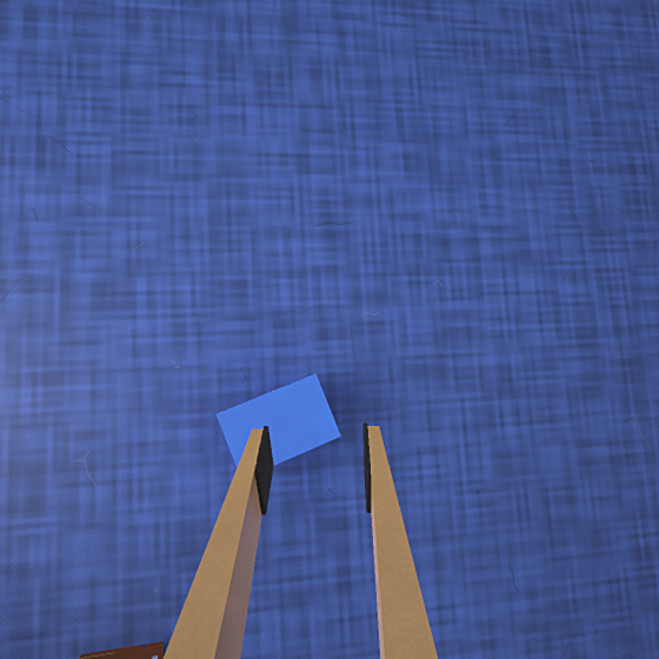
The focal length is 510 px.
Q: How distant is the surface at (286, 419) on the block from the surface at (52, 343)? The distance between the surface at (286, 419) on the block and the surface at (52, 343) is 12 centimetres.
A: 12 centimetres, as you mentioned.
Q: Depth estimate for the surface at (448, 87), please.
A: The camera is 29 centimetres from the surface at (448, 87).
